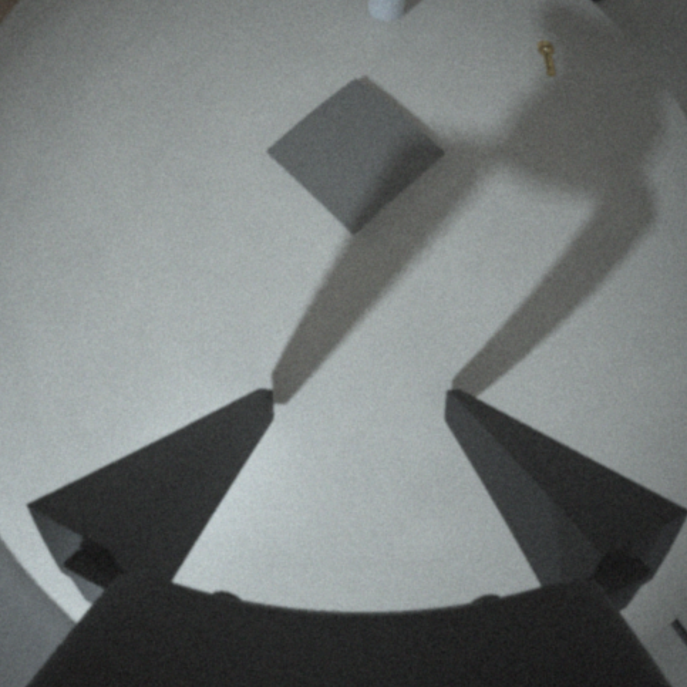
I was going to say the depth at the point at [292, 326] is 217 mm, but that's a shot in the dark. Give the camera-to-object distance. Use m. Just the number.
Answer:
0.155
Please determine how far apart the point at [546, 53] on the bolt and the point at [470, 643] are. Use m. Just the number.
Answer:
0.253
